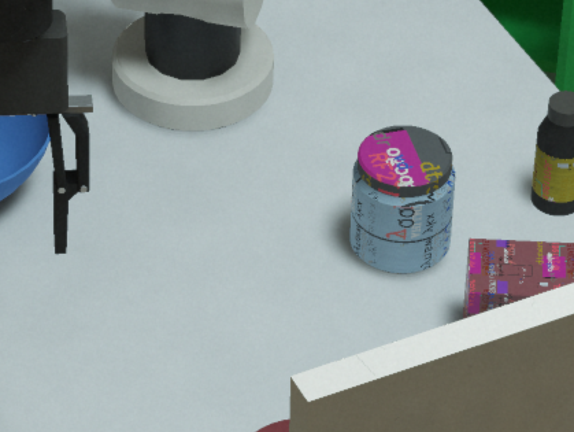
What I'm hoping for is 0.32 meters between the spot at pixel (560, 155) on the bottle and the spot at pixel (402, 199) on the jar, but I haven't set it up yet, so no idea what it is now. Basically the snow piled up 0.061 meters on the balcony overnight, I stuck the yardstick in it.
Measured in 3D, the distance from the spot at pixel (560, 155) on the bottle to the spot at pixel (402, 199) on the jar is 0.15 meters.
